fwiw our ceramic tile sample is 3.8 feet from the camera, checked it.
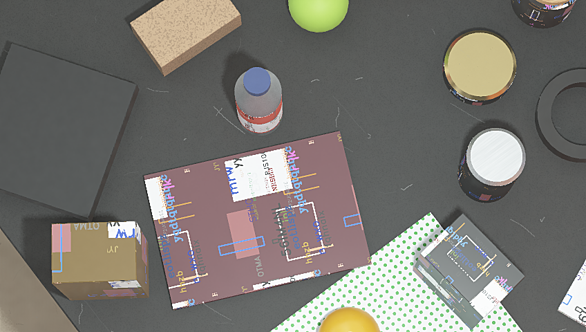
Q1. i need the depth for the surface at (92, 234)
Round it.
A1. 6 feet

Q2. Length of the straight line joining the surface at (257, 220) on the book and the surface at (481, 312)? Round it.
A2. 1 foot

